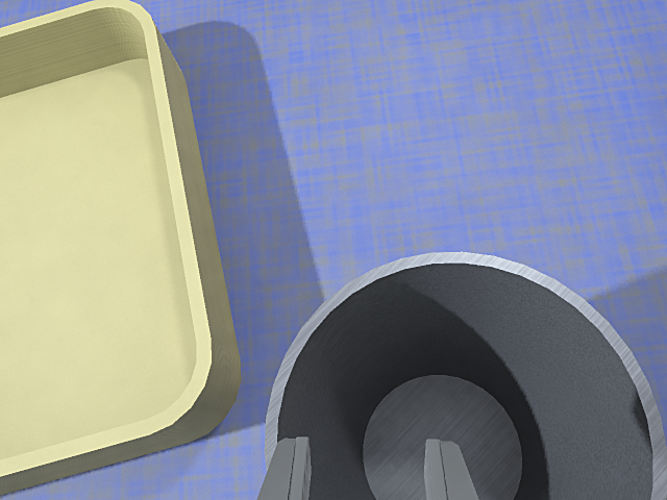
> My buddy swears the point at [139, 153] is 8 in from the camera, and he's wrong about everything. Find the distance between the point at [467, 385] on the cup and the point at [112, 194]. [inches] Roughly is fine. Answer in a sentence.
My estimate is 7 in.
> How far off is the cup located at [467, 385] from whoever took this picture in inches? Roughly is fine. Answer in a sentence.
It's about 9 in away.
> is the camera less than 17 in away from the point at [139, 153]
yes
